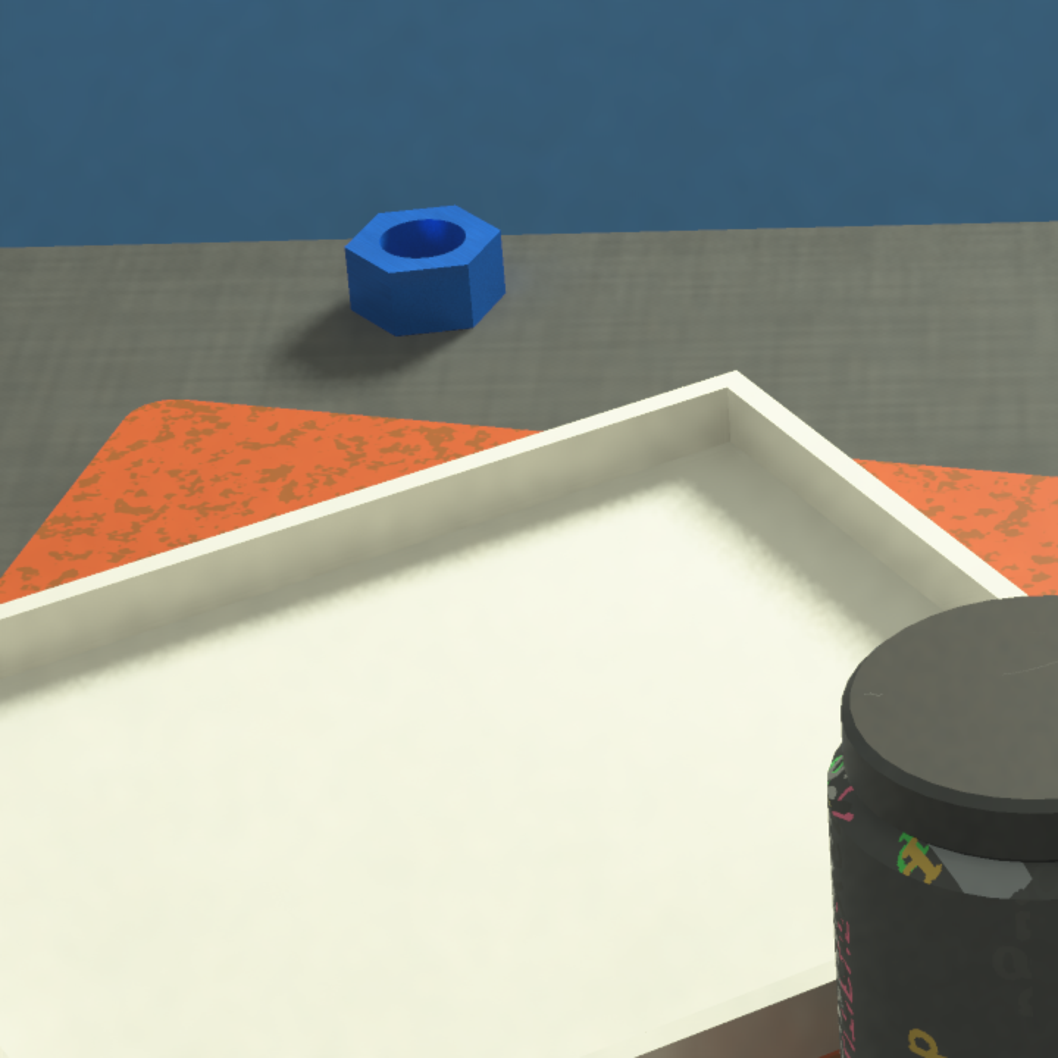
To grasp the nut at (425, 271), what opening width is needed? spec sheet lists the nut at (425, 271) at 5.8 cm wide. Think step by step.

Real span = 5.8 cm (from the question)
So the width is 5.8 cm.
